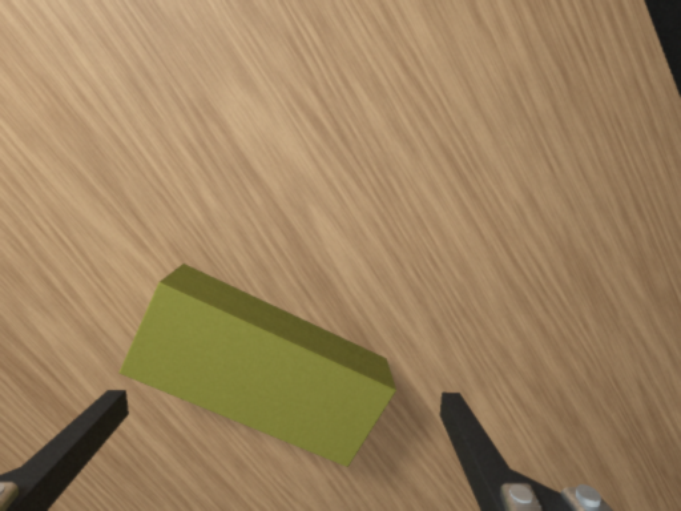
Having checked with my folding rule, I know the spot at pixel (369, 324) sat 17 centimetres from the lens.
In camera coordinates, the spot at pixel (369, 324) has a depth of 17 centimetres.
